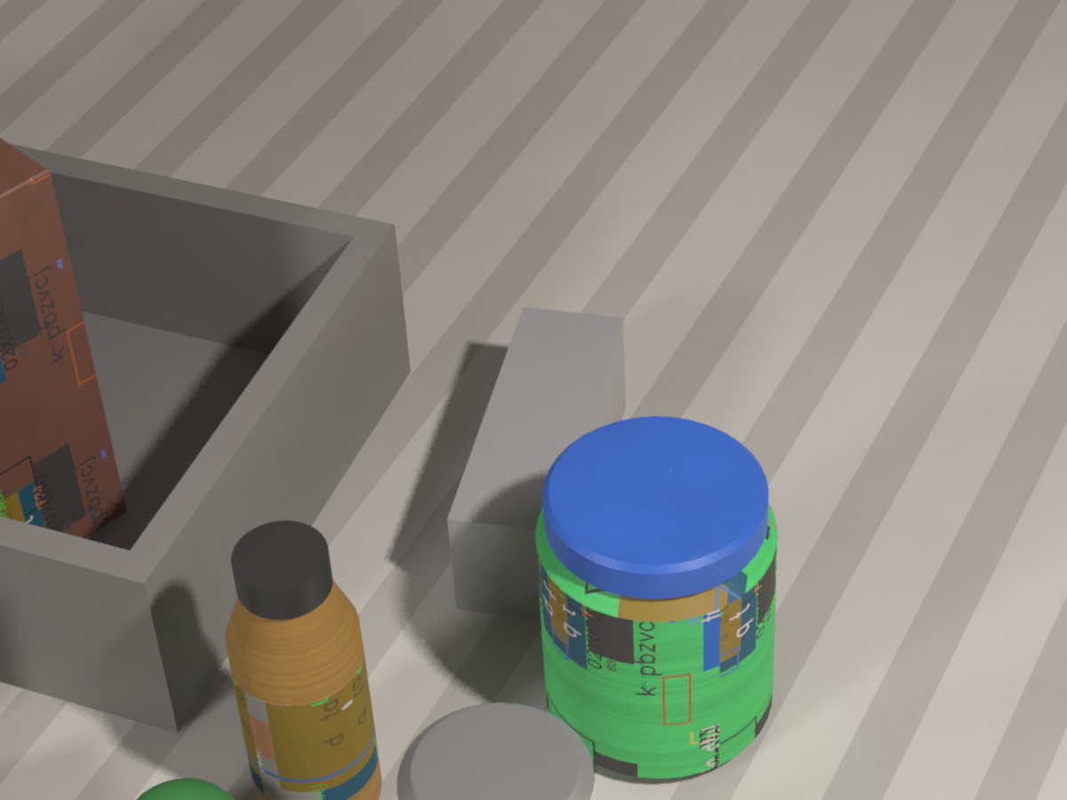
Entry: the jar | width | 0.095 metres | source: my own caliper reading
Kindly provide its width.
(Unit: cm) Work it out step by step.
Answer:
Physical size = 9.5 cm (your figure)
Answer: 9.5 cm
